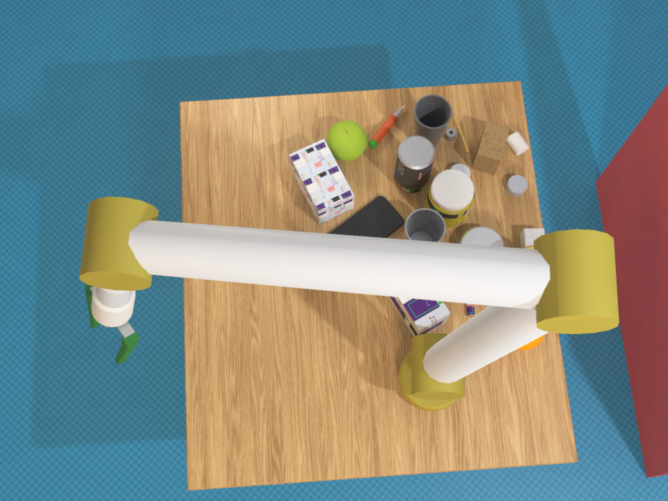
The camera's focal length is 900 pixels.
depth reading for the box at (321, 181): 162cm.
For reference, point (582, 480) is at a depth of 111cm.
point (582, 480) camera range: 111cm.
